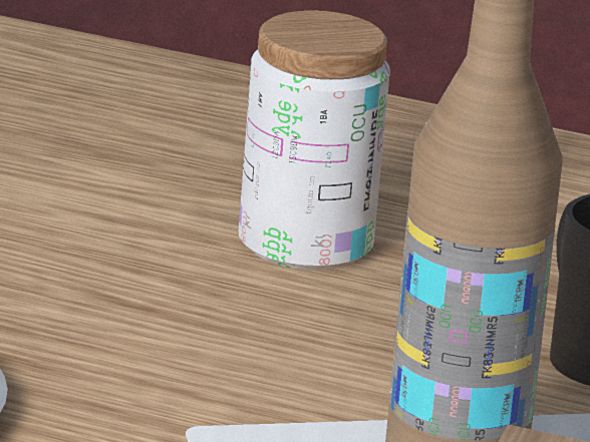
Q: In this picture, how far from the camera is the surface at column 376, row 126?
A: About 2.11 m.
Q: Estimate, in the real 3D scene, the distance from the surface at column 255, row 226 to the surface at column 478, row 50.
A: About 0.36 m.
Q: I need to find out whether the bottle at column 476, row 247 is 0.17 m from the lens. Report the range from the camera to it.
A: About 1.82 m.
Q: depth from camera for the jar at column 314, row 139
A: About 2.09 m.
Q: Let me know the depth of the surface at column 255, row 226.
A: About 2.13 m.
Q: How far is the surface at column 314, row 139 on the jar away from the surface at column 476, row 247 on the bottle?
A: About 0.29 m.
